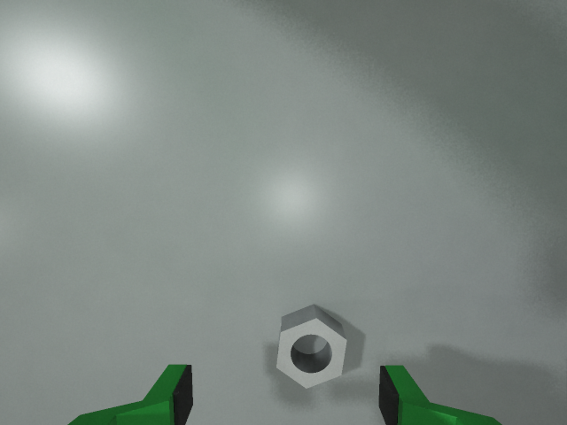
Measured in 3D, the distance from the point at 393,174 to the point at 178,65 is 14.1 cm.
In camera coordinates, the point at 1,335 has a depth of 22.3 cm.
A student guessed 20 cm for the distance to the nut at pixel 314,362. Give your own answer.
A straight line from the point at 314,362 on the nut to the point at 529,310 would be 13.9 cm long.
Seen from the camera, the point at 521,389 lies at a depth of 22.4 cm.
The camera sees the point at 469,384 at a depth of 22.4 cm.
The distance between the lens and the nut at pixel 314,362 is 21.2 cm.
